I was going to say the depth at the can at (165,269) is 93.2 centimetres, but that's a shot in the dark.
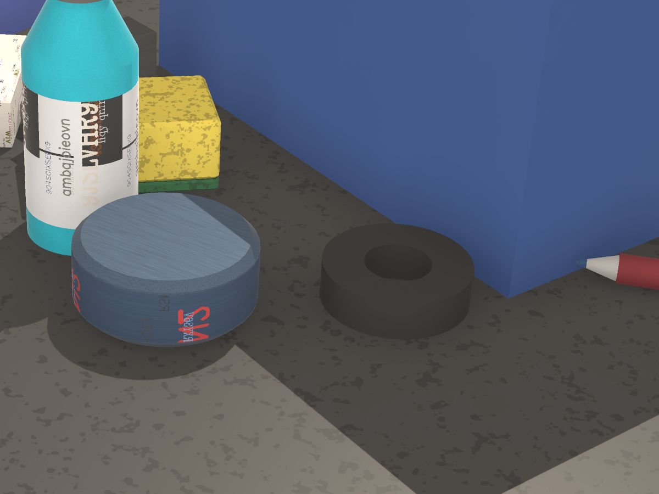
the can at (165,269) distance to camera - 71.2 centimetres
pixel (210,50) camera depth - 92.1 centimetres
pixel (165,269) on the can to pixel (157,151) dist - 12.9 centimetres
